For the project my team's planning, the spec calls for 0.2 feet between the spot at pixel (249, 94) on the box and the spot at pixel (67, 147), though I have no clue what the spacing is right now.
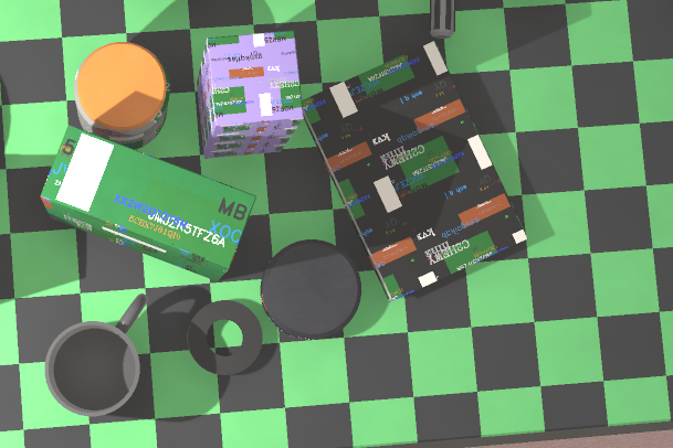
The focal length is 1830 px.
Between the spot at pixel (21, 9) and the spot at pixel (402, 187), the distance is 1.2 feet.
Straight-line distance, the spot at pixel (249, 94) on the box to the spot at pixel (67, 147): 0.5 feet.
